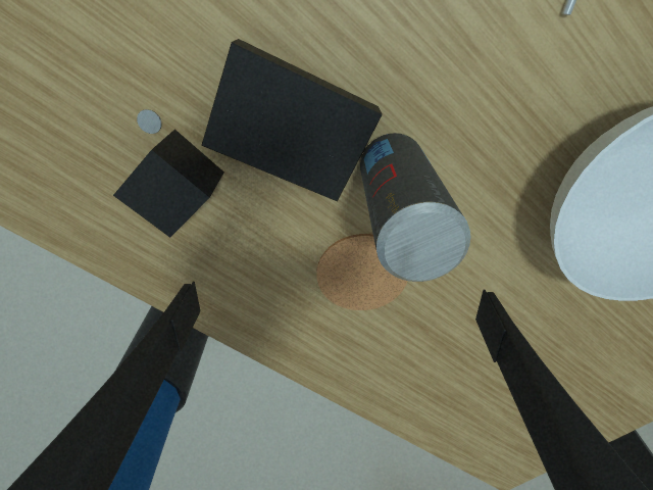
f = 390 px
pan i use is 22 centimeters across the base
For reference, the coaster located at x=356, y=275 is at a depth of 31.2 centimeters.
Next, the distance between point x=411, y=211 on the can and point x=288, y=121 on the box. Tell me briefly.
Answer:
Straight line: 10.3 centimeters.
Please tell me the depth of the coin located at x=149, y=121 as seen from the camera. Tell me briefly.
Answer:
25 centimeters.
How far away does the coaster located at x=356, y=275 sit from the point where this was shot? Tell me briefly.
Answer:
31.2 centimeters from the camera.
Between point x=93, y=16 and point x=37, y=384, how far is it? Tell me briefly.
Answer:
130 centimeters
